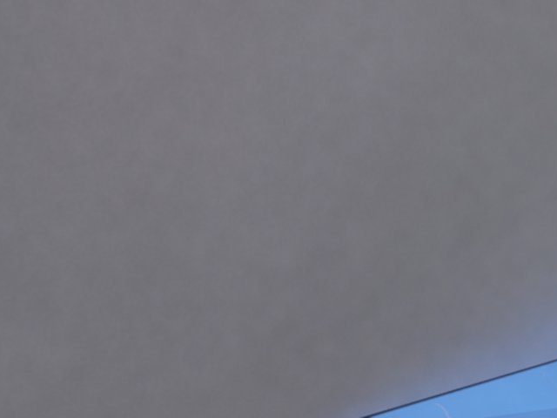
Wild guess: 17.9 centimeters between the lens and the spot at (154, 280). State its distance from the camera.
14.8 centimeters
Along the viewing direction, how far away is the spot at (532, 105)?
18.9 centimeters
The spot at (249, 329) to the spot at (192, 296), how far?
1.9 centimeters
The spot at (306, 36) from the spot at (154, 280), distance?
5.7 centimeters
